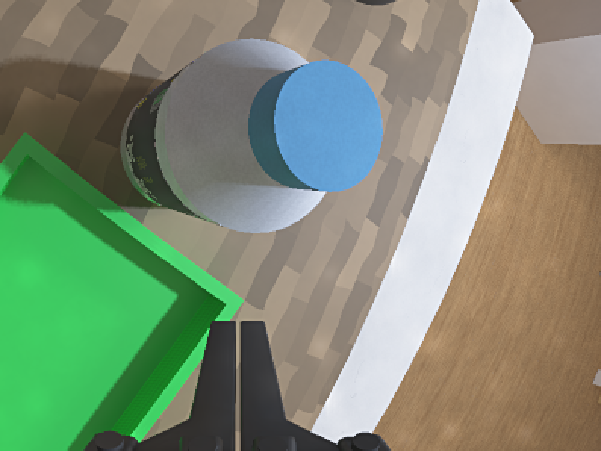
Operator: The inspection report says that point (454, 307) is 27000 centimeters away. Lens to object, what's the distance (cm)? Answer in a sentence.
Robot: That 27000 centimeters doesn't fit this picture. I'd estimate 136 centimeters.
